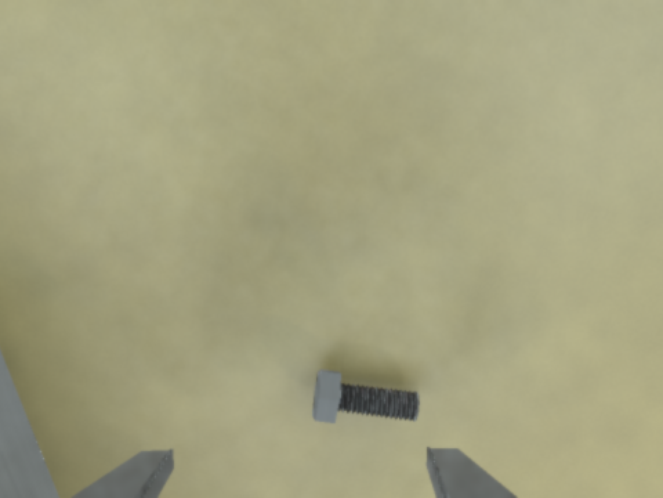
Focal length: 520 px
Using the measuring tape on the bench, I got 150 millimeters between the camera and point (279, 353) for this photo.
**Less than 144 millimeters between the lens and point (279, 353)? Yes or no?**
no

